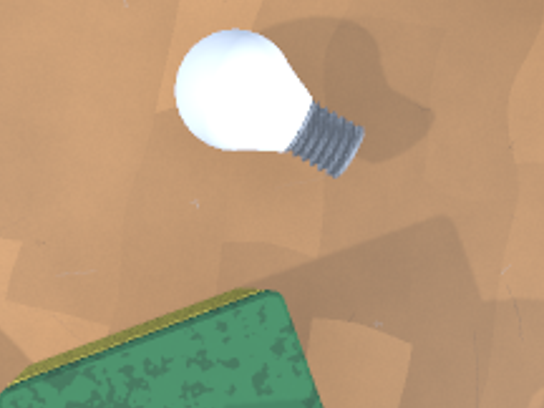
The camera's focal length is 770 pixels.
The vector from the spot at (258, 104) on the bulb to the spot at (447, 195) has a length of 0.061 m.
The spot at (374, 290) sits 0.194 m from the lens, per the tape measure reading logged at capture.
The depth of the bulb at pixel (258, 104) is 0.166 m.
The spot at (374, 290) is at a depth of 0.194 m.
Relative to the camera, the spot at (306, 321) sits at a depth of 0.19 m.
